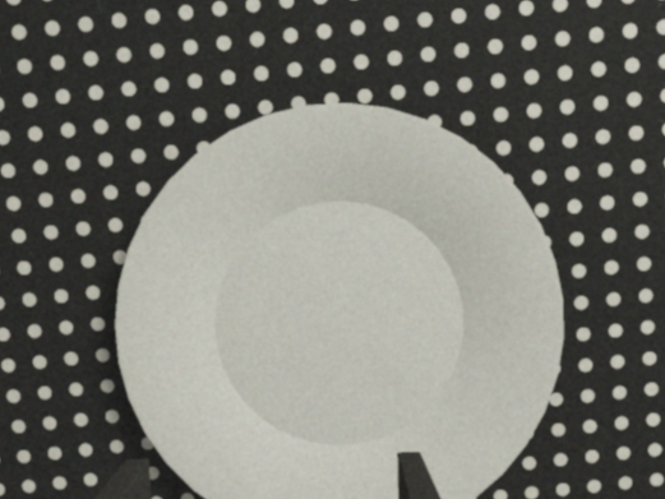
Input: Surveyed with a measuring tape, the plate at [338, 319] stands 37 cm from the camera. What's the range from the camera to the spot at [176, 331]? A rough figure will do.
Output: 36 cm
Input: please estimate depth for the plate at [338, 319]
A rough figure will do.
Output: 37 cm
